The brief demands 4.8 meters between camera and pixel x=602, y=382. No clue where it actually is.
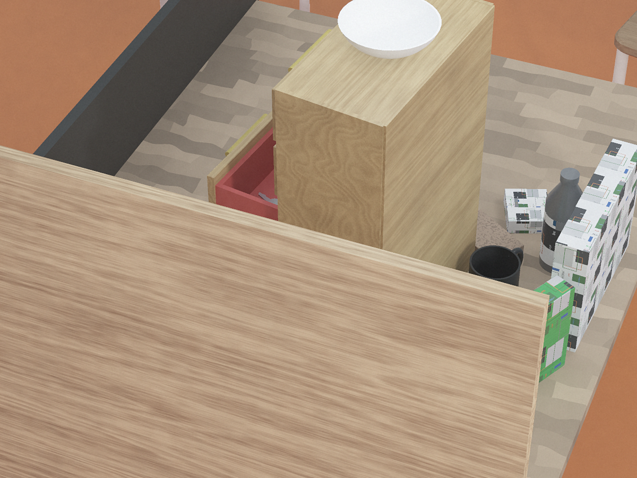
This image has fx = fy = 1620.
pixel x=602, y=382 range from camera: 3.5 meters
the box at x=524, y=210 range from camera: 2.7 meters
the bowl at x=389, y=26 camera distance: 2.3 meters
